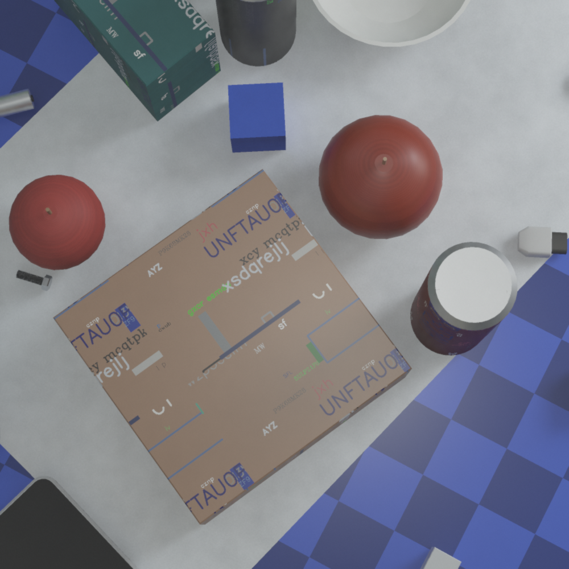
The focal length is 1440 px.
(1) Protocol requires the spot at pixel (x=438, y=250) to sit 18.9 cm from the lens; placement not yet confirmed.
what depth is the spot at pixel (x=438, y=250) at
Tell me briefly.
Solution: Around 98.9 cm.
